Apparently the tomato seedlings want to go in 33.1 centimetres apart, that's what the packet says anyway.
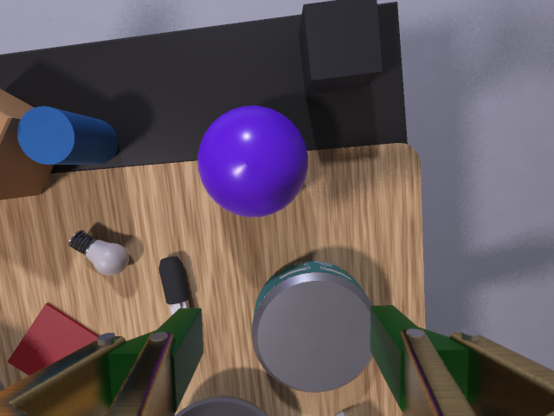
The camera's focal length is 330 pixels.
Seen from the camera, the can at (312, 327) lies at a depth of 21.3 centimetres.
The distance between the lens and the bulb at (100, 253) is 22.2 centimetres.
